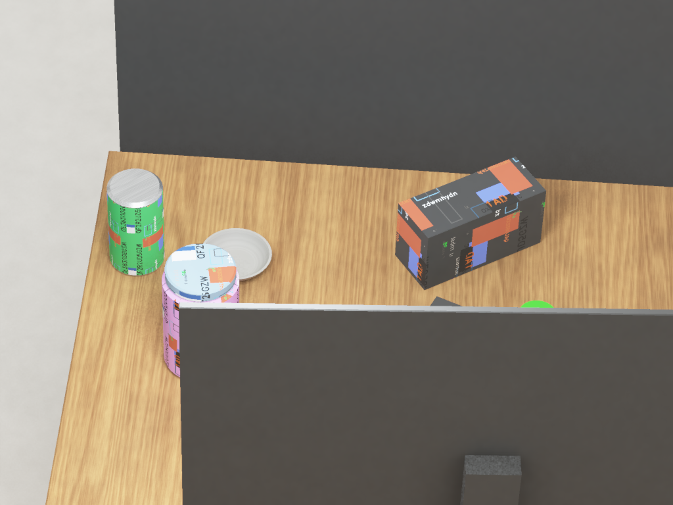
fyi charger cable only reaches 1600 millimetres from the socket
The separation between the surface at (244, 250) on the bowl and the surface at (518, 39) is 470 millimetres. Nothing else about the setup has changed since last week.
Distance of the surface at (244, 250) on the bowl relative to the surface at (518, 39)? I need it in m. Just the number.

0.47

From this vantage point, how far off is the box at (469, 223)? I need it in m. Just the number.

3.22

